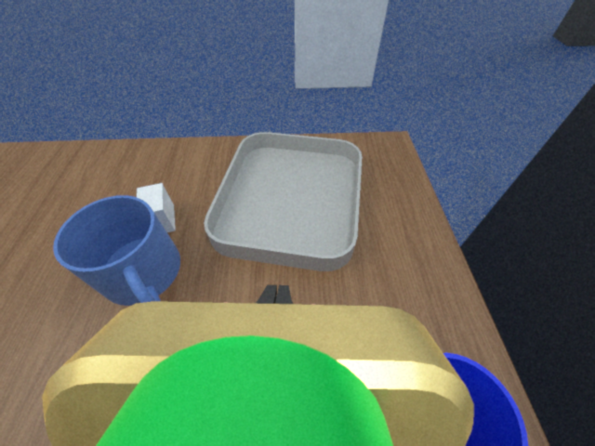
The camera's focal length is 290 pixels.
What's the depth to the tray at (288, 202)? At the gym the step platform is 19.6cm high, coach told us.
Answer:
It's about 37.9cm away.
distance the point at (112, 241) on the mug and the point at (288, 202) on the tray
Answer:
I get 21cm.
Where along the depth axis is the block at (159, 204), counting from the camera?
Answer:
The camera is 32.7cm from the block at (159, 204).
